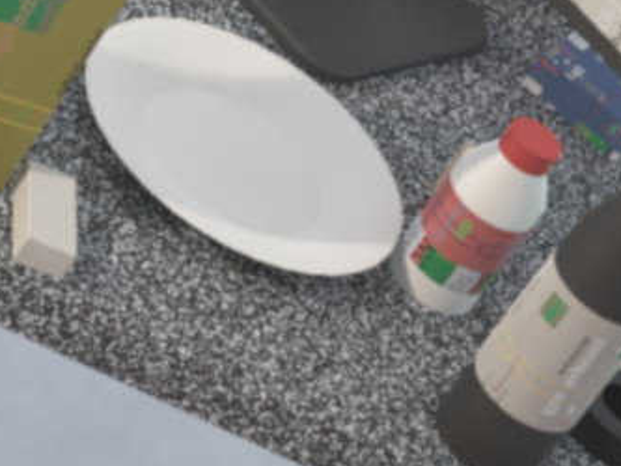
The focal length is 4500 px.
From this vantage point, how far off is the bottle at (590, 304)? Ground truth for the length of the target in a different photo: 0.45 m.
~2.18 m.
